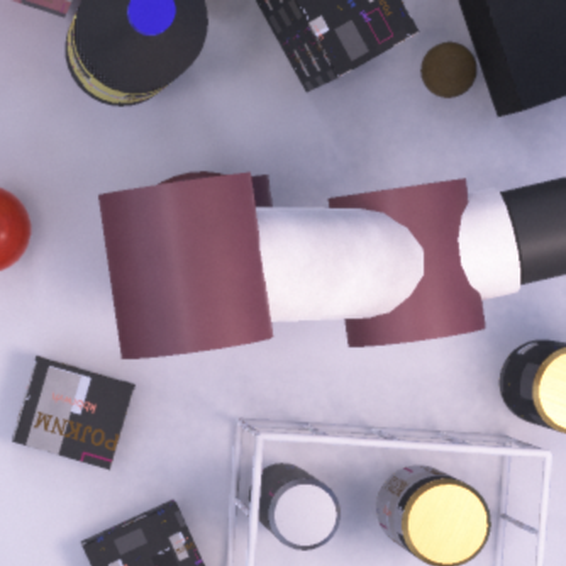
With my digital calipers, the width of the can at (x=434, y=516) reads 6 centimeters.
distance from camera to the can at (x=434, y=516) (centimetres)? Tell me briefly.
166 centimeters.

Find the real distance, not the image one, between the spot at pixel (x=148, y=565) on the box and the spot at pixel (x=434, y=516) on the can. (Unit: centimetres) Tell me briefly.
21 centimeters

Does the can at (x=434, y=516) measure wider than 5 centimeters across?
Yes.

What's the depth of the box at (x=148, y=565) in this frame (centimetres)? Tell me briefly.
174 centimeters.

